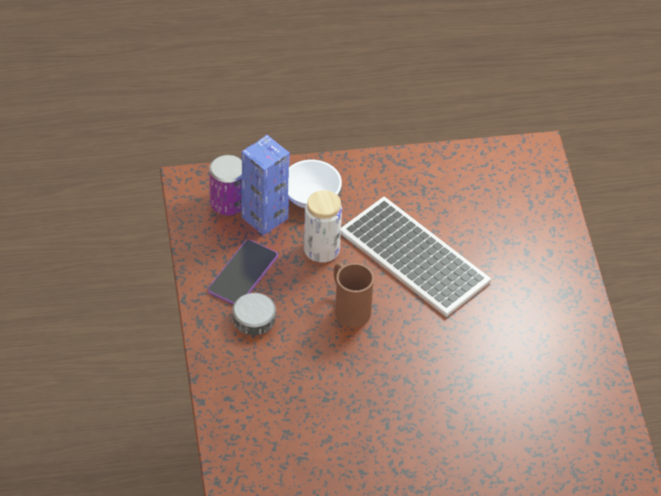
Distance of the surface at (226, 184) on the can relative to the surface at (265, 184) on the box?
approx. 0.11 meters
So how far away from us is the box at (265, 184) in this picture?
approx. 4.32 meters
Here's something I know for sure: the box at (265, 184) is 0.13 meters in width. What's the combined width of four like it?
0.52 meters
